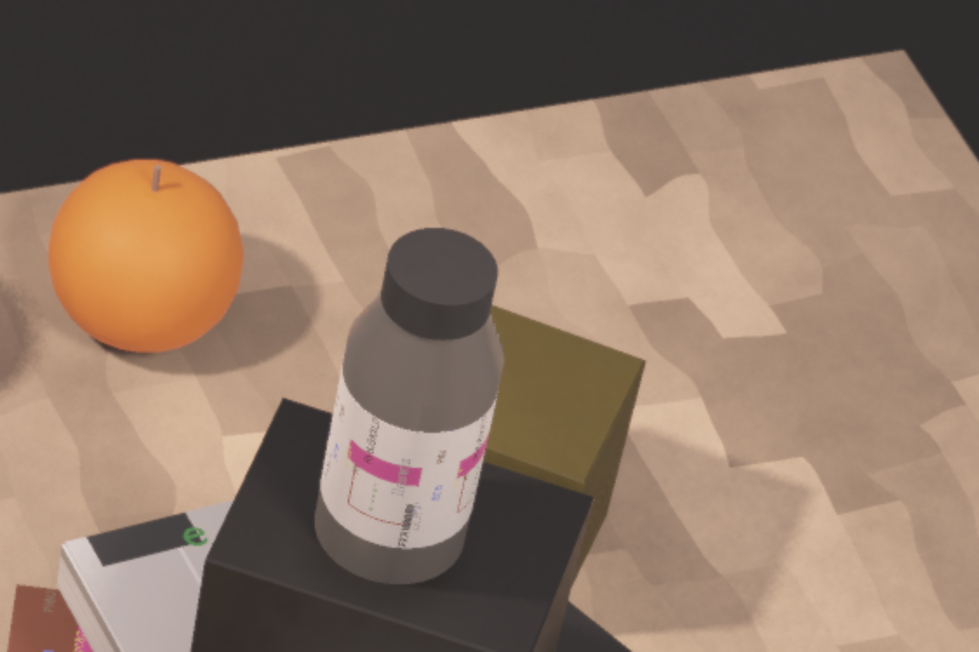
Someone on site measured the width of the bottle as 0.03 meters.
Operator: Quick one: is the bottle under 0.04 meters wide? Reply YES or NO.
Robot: YES.
